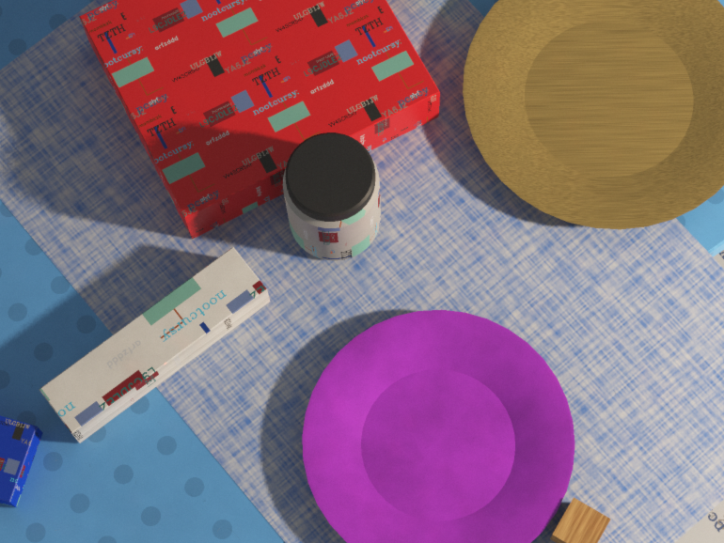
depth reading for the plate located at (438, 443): 137 cm
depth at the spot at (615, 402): 139 cm
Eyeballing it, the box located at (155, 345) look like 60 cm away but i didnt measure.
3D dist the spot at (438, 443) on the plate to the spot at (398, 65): 30 cm
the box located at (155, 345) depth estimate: 137 cm
